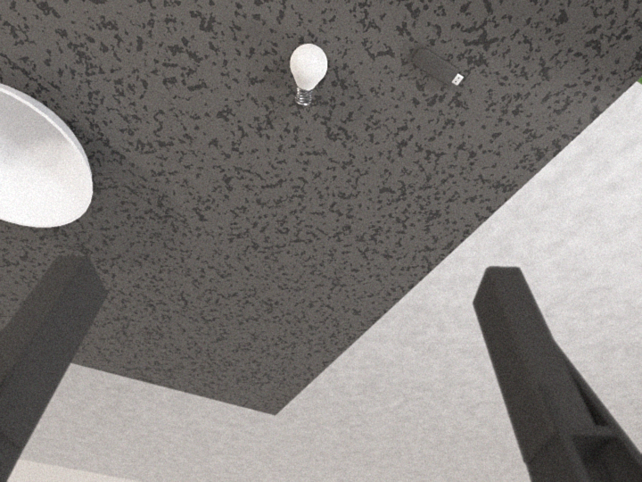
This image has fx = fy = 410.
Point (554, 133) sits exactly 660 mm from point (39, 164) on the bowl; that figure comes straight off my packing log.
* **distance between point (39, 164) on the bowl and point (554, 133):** 660 mm
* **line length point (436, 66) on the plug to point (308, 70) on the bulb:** 139 mm
